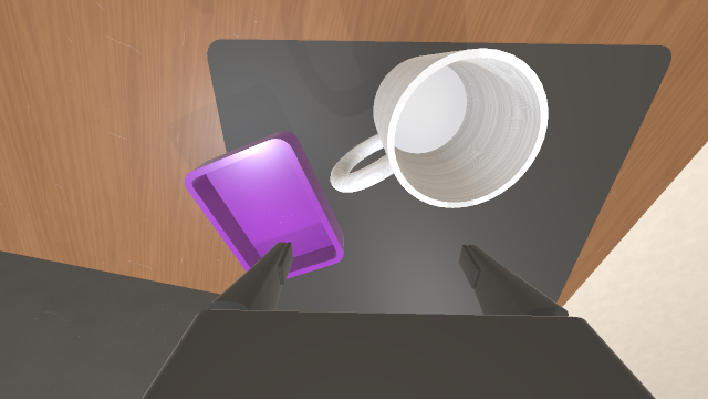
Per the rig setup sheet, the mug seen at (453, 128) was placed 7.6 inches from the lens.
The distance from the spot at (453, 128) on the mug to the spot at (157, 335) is 24.5 inches.
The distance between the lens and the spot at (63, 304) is 20 inches.
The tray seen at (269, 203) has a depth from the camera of 8.7 inches.
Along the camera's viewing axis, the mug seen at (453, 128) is 7.6 inches out.
